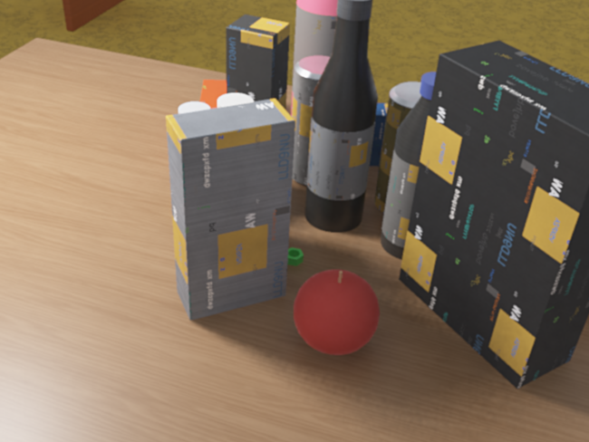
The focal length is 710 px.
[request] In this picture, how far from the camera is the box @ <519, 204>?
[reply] 0.503 meters
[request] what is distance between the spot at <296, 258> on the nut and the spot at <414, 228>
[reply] 0.116 meters
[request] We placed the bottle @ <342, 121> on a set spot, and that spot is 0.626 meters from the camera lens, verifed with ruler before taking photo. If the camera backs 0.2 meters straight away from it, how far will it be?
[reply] 0.826 meters
